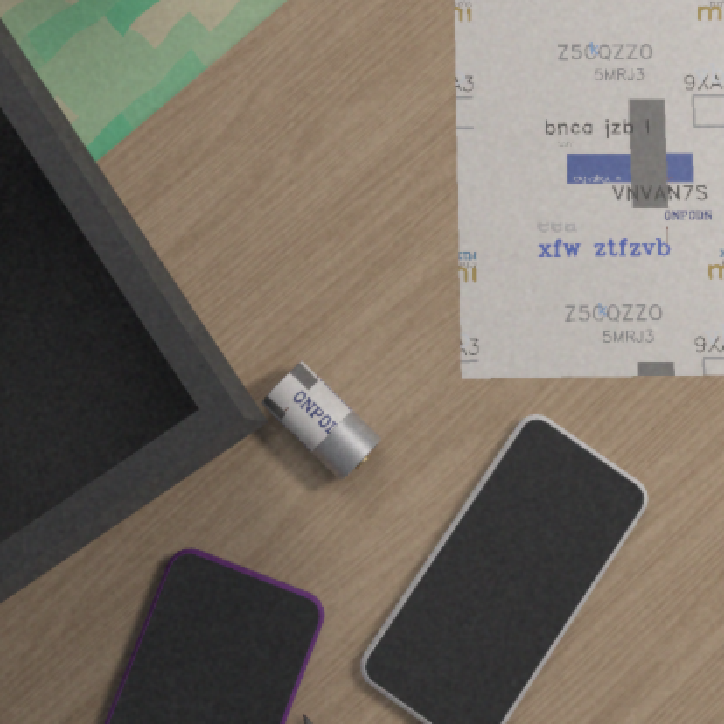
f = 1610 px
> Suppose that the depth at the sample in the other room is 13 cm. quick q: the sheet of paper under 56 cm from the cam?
no
